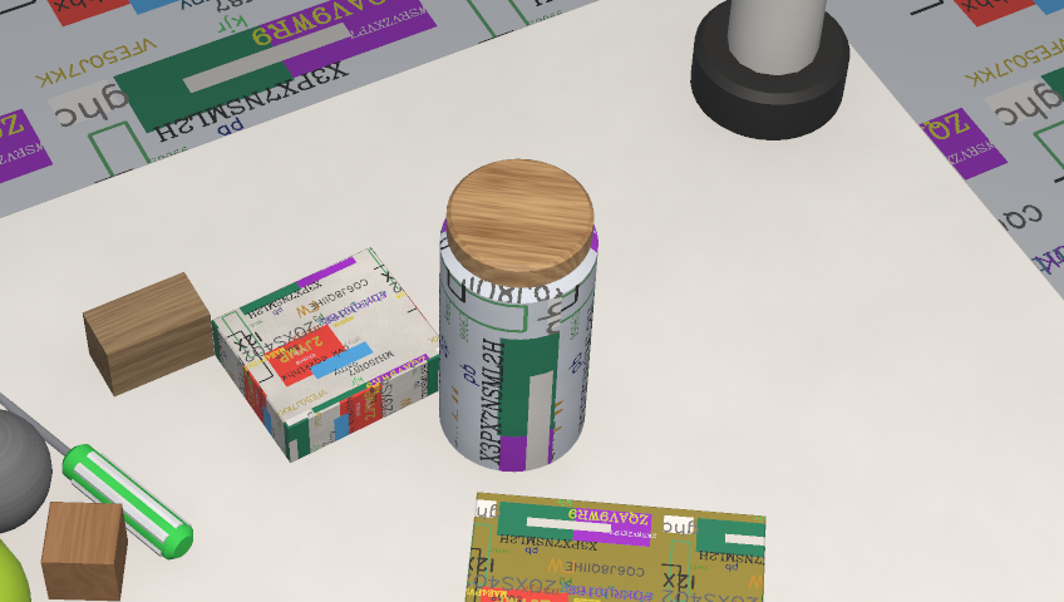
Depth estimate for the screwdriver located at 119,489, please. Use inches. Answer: ~46.6 in
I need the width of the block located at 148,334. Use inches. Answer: ~2.3 in
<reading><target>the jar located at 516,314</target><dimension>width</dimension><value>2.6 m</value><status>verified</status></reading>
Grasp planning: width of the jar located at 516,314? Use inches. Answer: Roughly 2.6 in. The 2.6 m figure must have the wrong number or unit.
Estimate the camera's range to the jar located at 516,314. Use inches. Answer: ~44.1 in
